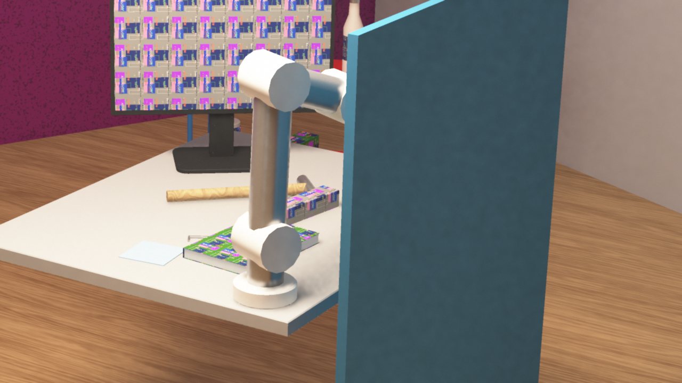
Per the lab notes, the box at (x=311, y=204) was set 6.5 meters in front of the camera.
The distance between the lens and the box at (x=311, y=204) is 6.5 meters.
